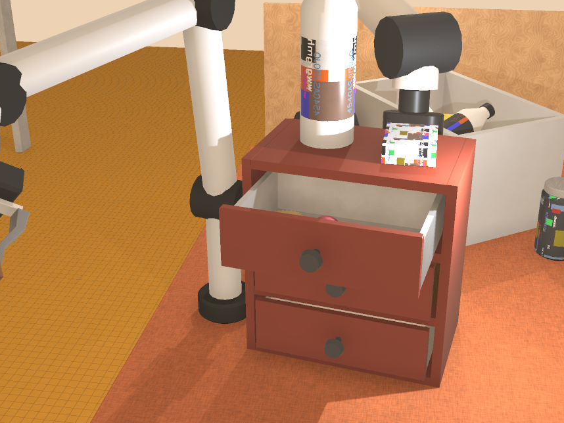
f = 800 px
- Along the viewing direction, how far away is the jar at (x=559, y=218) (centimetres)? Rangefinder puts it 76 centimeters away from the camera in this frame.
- 76 centimeters.
